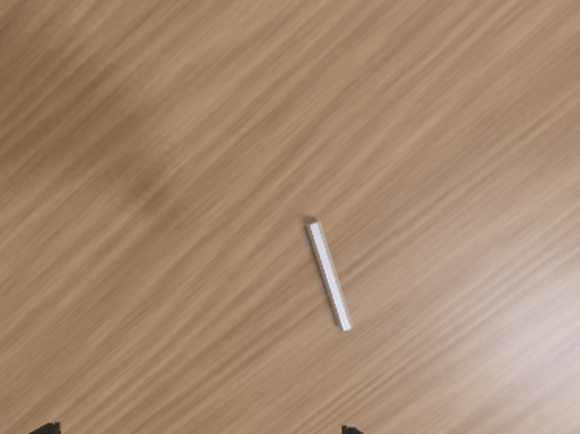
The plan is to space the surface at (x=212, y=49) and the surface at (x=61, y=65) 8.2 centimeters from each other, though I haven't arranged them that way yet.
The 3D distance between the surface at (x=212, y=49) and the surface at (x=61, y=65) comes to 6 centimeters.
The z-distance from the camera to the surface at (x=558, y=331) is 28.3 centimeters.
